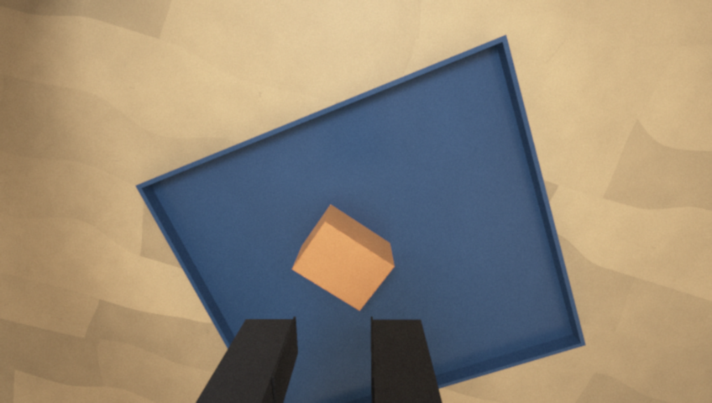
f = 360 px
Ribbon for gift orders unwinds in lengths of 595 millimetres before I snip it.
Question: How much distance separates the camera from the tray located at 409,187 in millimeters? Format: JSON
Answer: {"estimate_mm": 261}

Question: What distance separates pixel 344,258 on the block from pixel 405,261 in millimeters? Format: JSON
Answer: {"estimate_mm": 65}

